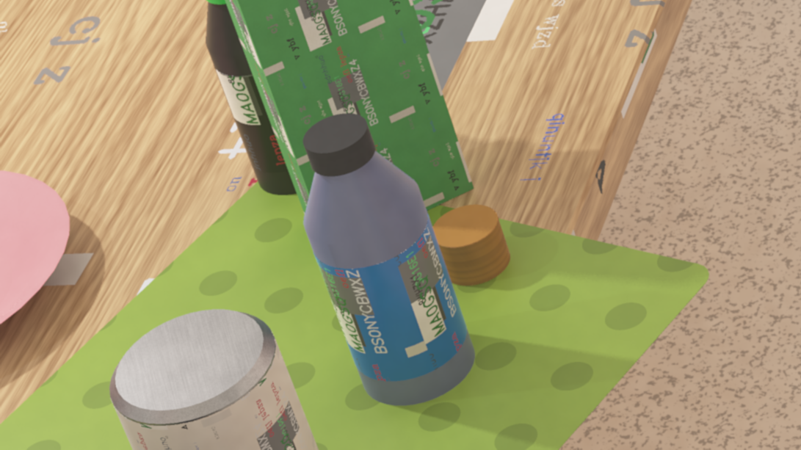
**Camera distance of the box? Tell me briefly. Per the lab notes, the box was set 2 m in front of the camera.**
The depth is 2 m.

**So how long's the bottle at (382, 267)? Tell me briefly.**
0.2 m.

